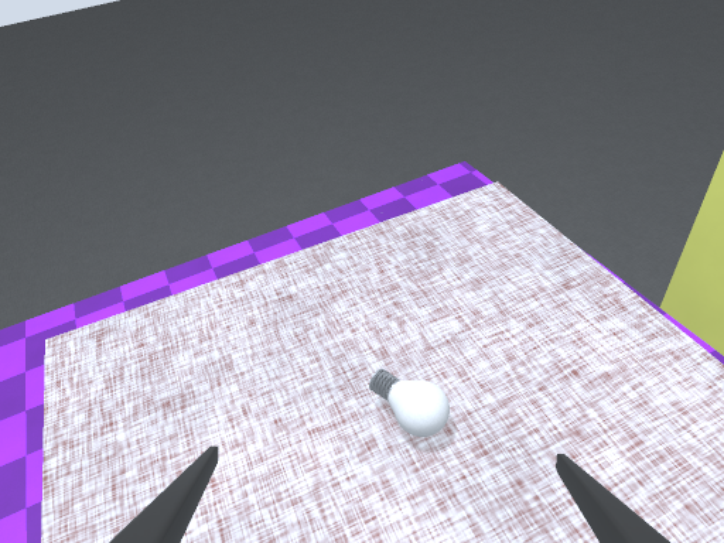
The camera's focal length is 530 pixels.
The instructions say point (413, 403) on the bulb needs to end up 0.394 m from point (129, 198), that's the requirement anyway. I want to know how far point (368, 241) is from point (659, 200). Roughly 1.537 m
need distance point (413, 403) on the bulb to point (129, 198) Roughly 1.883 m
